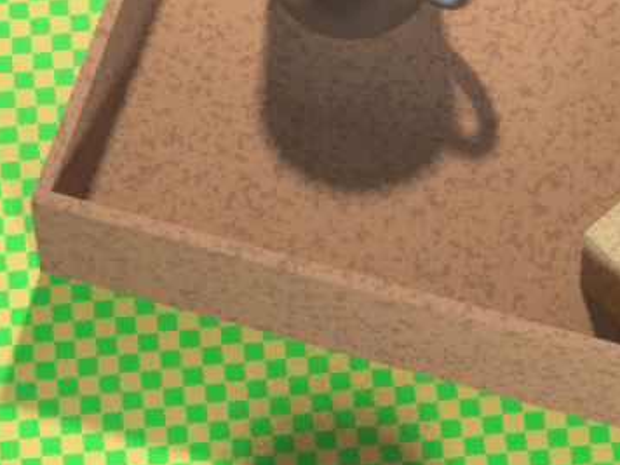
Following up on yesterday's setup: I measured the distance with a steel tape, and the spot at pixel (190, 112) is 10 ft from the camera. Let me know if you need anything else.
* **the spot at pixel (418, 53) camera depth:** 10 ft
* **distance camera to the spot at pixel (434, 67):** 10 ft
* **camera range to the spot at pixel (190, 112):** 10 ft
